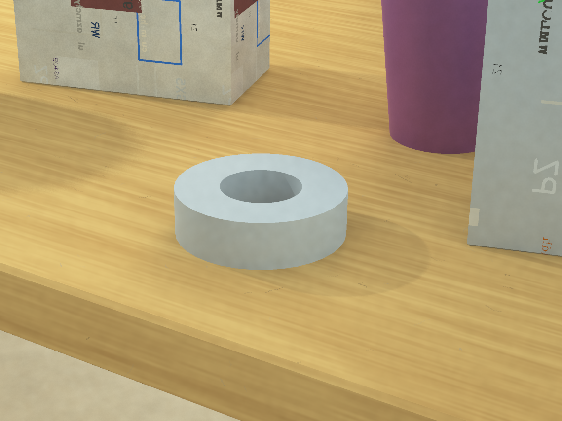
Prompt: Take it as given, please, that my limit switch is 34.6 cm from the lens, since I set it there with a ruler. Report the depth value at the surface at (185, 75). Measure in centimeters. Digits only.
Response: 58.5

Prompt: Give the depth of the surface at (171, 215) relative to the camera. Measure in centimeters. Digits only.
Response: 46.6

